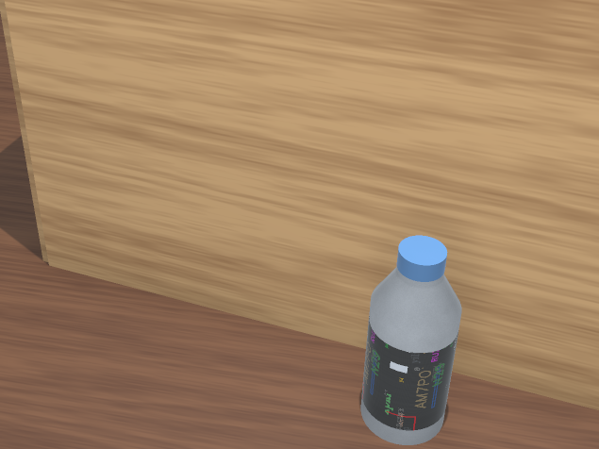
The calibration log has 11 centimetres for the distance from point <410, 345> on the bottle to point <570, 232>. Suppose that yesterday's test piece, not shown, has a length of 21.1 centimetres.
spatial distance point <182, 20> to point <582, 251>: 26.4 centimetres
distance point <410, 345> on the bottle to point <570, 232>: 11 centimetres
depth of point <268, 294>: 58.3 centimetres
